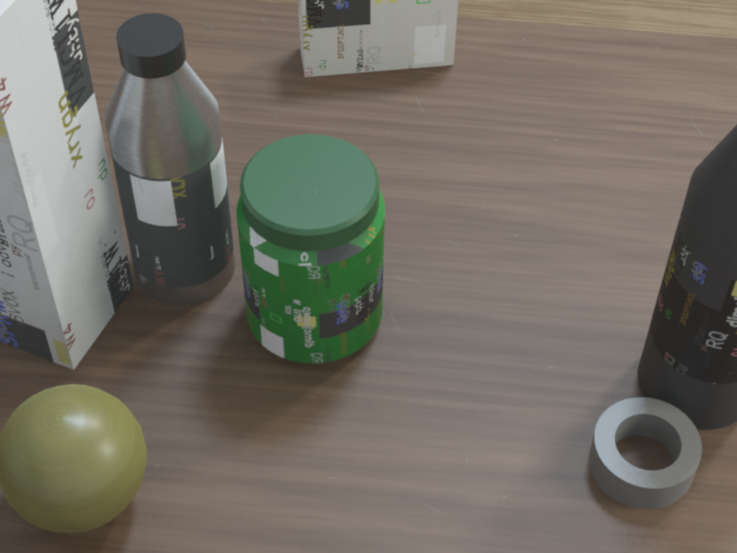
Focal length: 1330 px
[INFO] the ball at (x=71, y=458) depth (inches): 22.7
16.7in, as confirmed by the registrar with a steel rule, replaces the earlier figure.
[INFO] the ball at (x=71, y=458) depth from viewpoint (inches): 16.7
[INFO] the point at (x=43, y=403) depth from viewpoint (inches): 17.1
